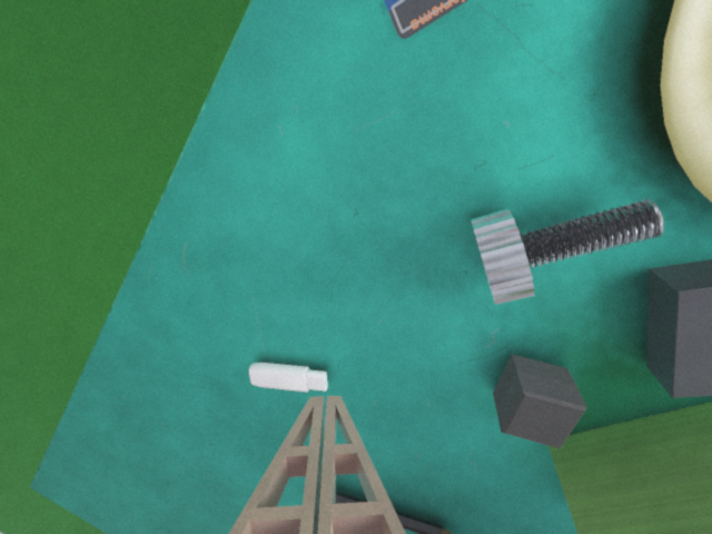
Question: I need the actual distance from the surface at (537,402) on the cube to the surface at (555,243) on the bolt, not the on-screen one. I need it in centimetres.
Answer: 7.8 cm

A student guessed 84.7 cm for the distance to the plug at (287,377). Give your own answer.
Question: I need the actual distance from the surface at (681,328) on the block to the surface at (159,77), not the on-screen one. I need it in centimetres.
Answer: 136.3 cm

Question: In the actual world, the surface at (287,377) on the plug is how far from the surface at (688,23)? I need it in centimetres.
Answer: 23.4 cm

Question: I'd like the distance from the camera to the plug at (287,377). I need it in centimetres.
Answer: 22 cm

